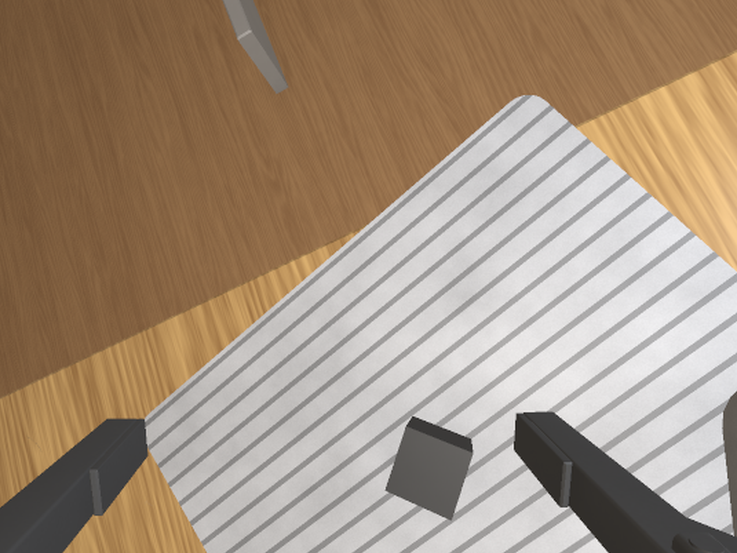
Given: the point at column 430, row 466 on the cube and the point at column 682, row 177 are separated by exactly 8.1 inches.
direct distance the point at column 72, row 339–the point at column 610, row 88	60.4 inches.
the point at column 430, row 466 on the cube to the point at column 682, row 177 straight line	8.1 inches.
